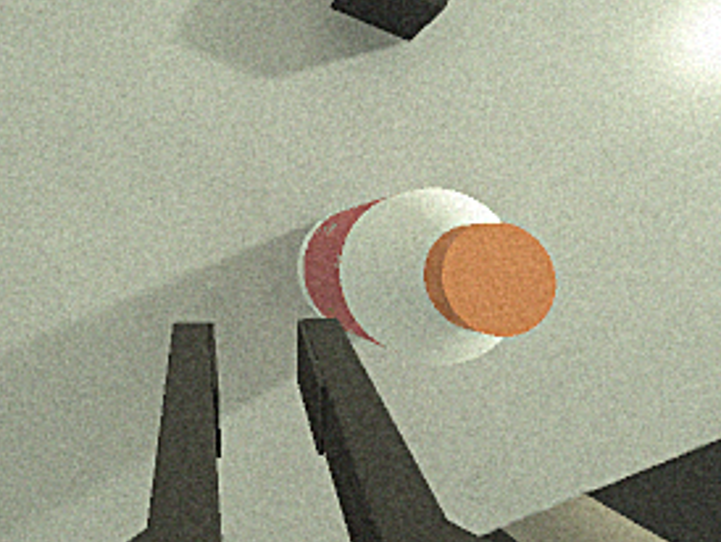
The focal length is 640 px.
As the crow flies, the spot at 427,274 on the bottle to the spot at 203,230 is 14 centimetres.
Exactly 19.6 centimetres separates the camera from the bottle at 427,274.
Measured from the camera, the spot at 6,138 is 27.1 centimetres away.
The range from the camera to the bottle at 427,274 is 19.6 centimetres.
